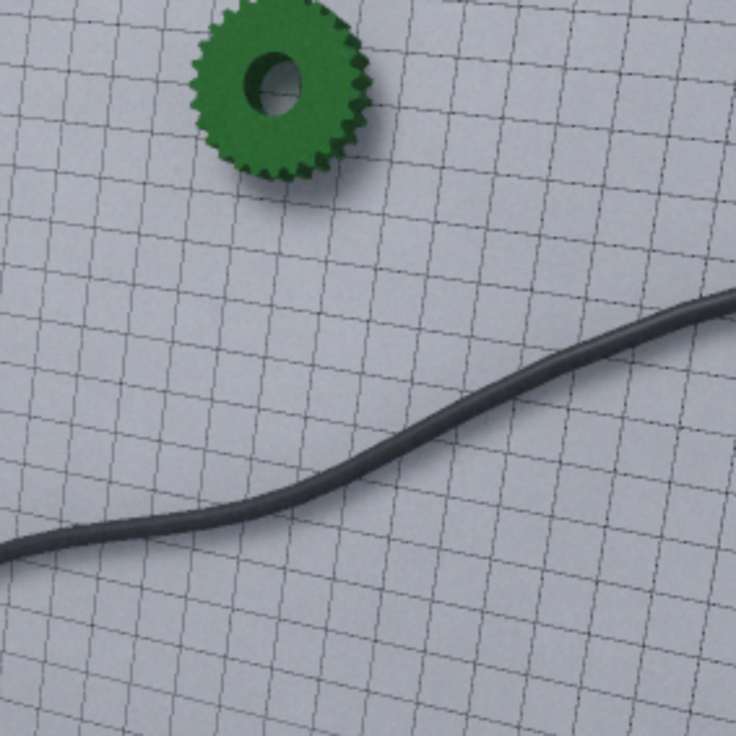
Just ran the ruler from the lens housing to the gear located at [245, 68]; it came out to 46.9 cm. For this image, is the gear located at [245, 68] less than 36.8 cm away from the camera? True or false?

false

